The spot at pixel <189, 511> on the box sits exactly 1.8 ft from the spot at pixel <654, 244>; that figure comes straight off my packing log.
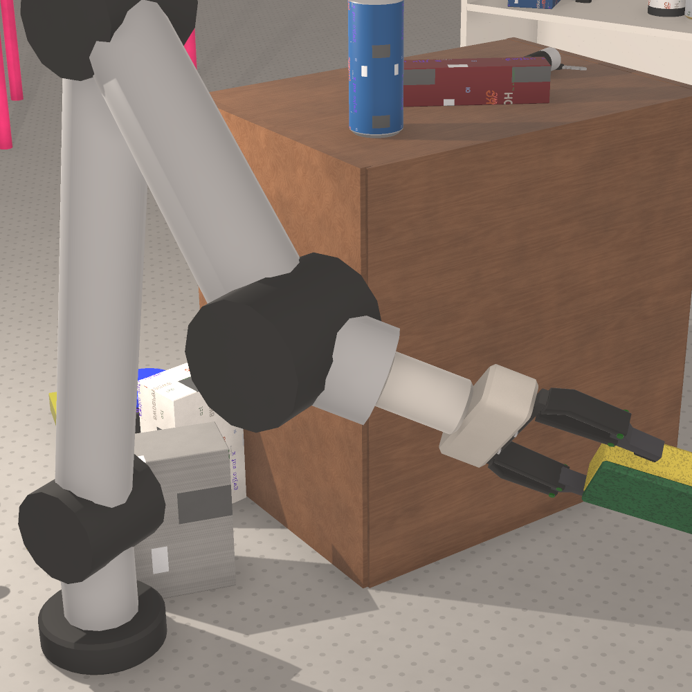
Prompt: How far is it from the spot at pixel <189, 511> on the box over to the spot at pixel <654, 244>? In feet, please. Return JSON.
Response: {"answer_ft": 1.8}

